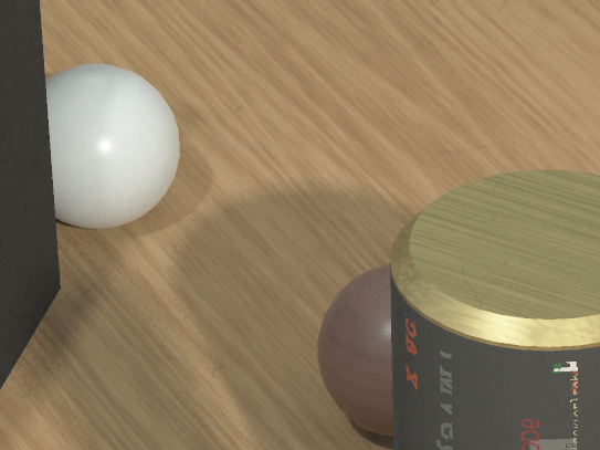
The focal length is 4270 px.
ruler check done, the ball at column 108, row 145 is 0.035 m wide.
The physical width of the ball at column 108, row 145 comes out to 0.035 m.
